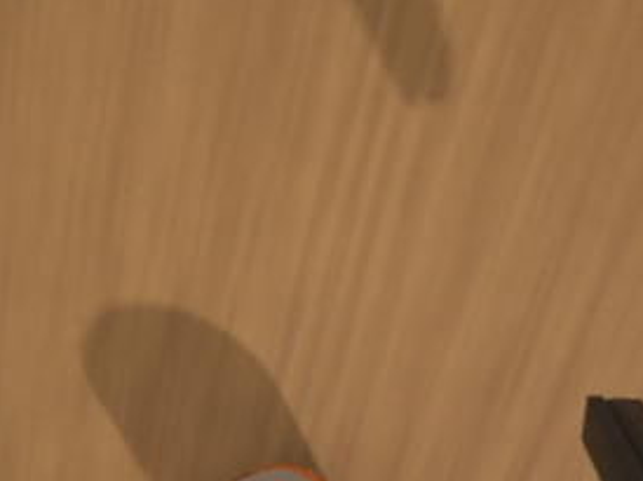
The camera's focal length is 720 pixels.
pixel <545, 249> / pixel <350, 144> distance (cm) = 4
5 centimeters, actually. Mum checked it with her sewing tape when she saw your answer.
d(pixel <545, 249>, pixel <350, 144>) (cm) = 5
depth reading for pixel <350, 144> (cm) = 15
